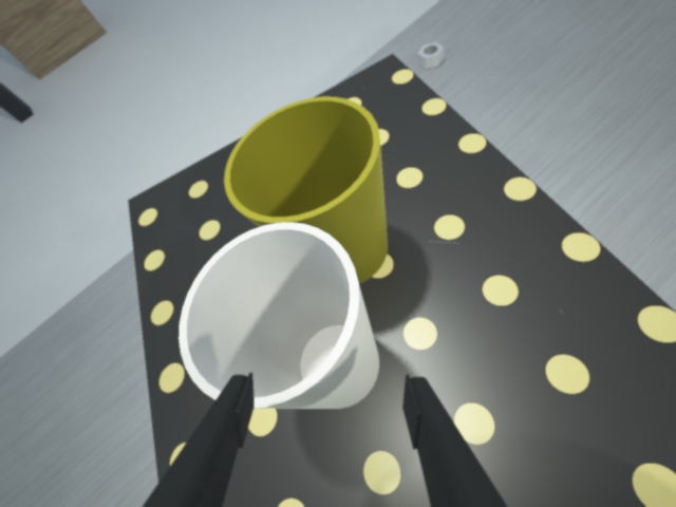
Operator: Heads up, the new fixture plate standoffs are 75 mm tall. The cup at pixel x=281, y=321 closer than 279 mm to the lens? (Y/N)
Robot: Y.
